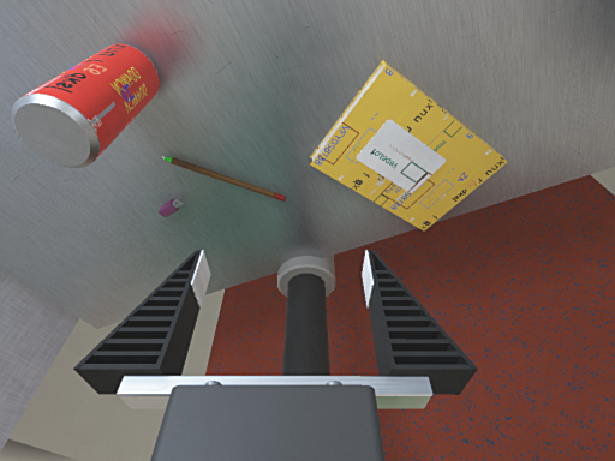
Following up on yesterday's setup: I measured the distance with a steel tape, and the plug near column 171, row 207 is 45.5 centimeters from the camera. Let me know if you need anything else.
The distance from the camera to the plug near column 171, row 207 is 45.5 centimeters.
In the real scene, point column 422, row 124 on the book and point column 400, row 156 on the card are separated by 4.3 centimeters, point to point.
